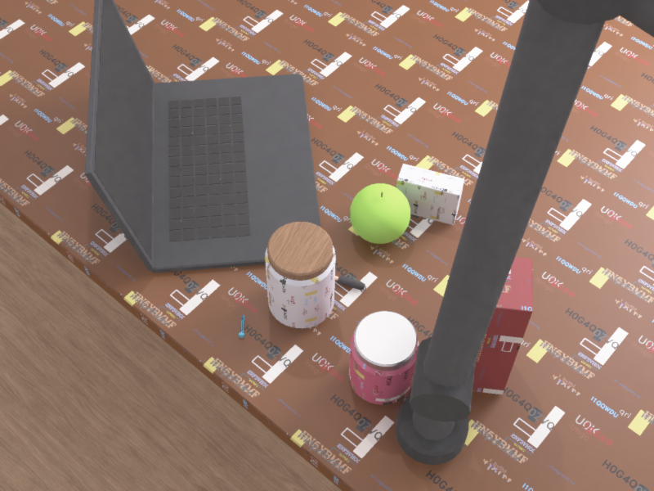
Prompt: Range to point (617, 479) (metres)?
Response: Roughly 1.137 m.

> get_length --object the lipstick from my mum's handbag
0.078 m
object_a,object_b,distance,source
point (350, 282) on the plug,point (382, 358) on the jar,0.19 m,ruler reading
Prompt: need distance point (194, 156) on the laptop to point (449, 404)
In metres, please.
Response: Roughly 0.584 m.

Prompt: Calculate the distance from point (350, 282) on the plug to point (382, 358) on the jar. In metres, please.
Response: 0.19 m.

